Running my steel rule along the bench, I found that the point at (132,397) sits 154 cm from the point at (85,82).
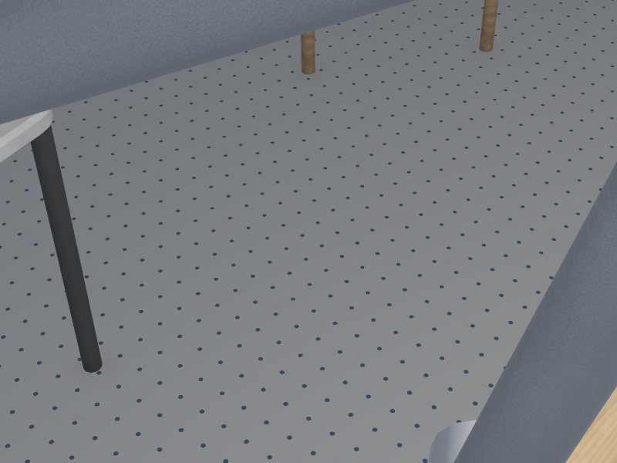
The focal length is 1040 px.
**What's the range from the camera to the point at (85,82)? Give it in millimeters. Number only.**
464

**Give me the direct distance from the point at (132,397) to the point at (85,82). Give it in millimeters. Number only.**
1540

